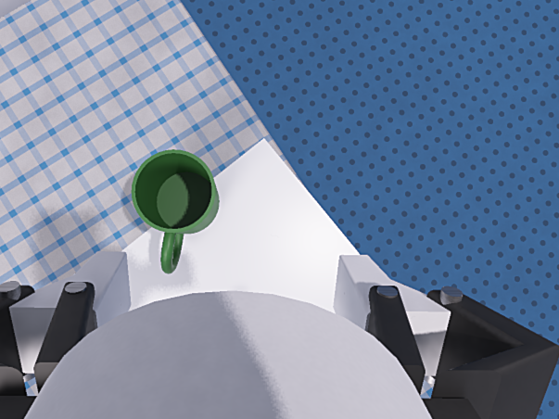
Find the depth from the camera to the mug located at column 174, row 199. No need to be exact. around 41 cm
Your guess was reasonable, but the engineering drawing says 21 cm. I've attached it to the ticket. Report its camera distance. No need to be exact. 21 cm
